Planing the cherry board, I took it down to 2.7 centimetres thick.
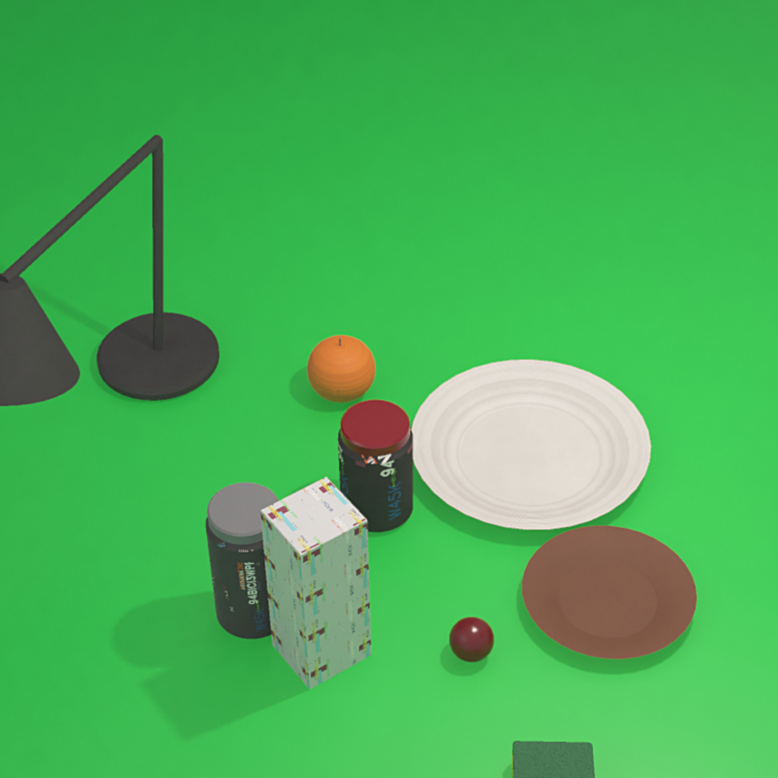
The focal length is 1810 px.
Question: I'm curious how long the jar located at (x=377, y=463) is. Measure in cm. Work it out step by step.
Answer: Depth ~ 180.5 cm
Edge pixels: (373, 400), (378, 531)
Size in pixels = sqrt((378 - 373)**2 + (531 - 400)**2) = 131 px
Actual size = depth * size in pixels / focal length = 180.5 * 131 / 1810 = 13.1 cm
